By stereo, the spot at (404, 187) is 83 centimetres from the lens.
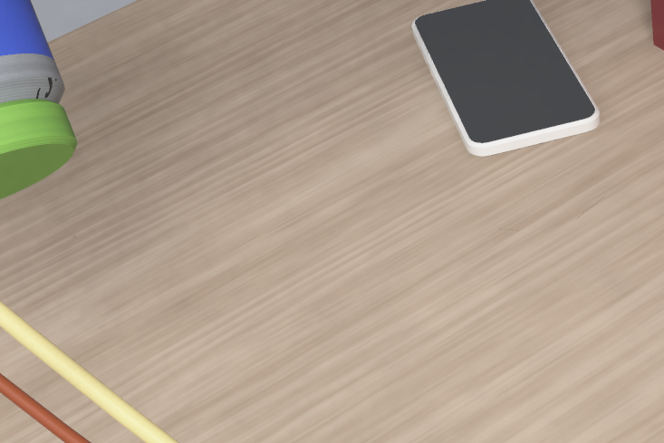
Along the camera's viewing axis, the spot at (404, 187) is 83 centimetres out.
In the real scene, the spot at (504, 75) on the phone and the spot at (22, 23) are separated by 40.2 centimetres, point to point.
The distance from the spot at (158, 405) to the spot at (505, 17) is 30.7 centimetres.
